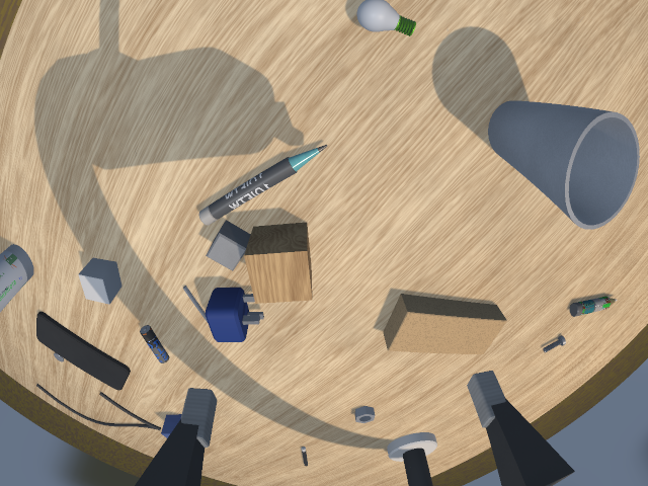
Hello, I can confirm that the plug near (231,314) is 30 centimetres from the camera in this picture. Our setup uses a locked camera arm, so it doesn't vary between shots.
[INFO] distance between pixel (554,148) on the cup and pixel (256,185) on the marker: 23.1 centimetres
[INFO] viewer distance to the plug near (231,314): 30 centimetres
